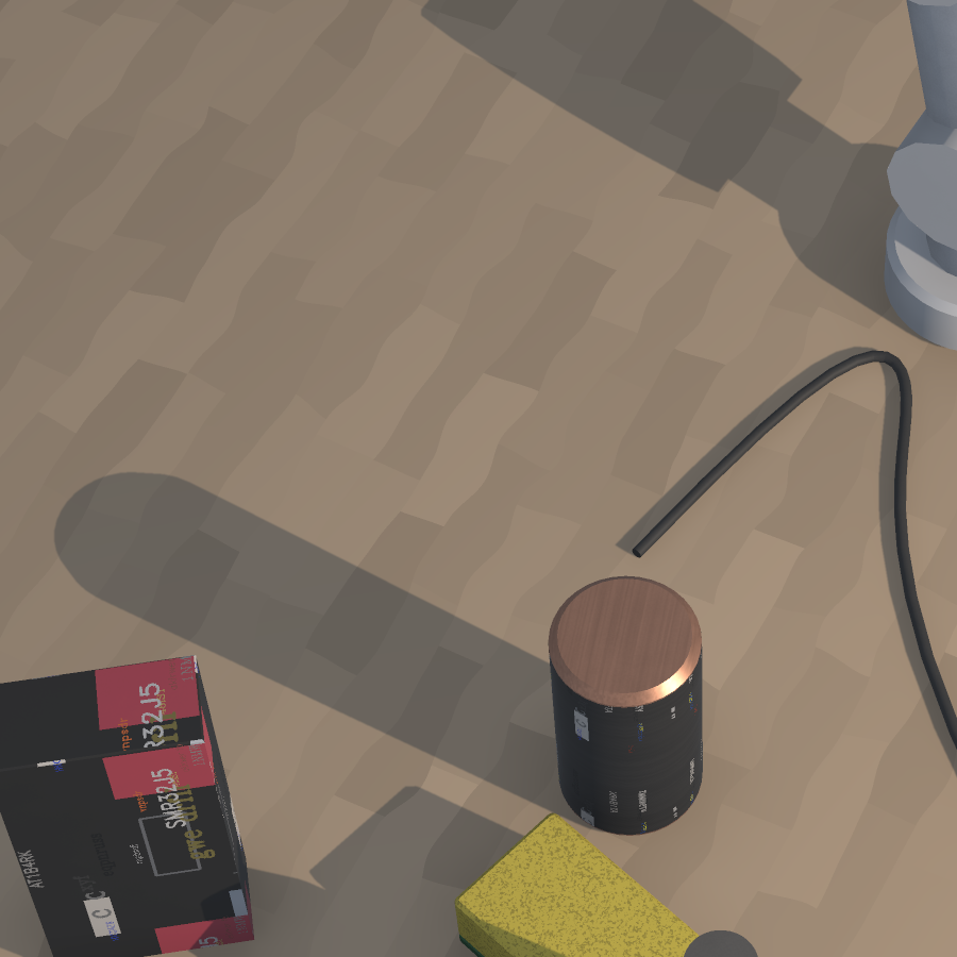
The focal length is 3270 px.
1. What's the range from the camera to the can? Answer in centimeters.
139 cm
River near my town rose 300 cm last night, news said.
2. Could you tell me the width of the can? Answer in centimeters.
6 cm
